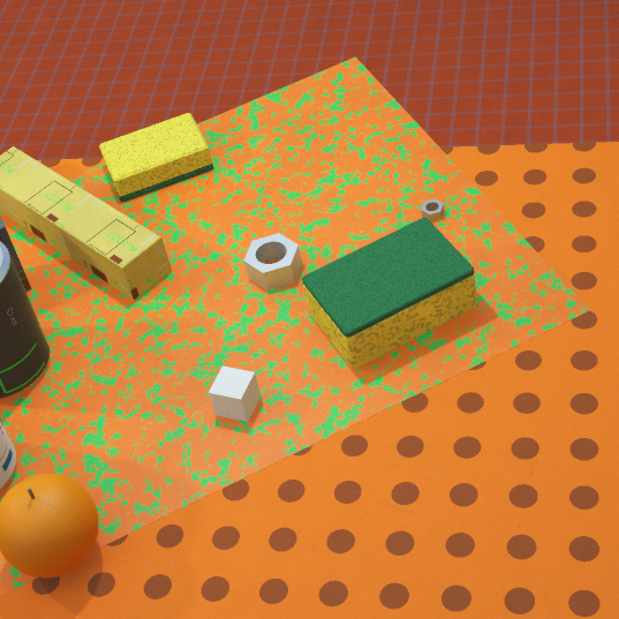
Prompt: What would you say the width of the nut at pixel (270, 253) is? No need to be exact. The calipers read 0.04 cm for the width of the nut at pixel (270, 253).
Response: It looks closer to 0.04 m, so I'd double-check that 0.04 cm.

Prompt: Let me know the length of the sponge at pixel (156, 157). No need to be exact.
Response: Roughly 0.09 m at its longest.

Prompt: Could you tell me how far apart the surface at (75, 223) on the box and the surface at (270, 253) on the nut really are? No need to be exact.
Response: approx 0.16 m

